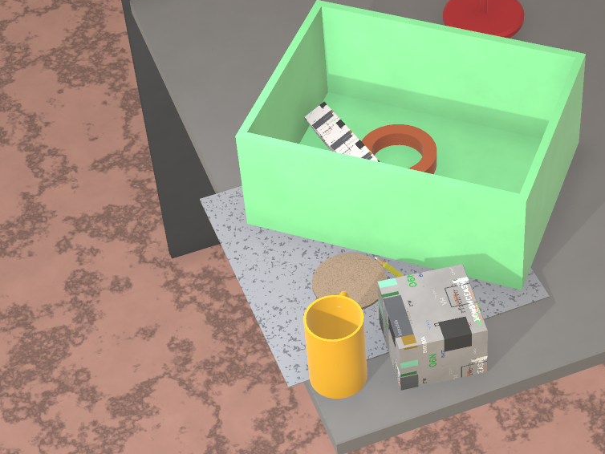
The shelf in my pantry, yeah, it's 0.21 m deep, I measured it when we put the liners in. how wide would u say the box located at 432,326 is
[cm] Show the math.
Depth ≈ 202.9 cm
Edge pixels: (385, 336), (481, 316)
Size in pixels = √((481 − 385)² + (336 − 316)²) = 98 px
Focal length ≈ 1610 px
Actual size = depth × size in pixels ÷ focal length = 202.9 × 98 ÷ 1610 = 12.4 cm
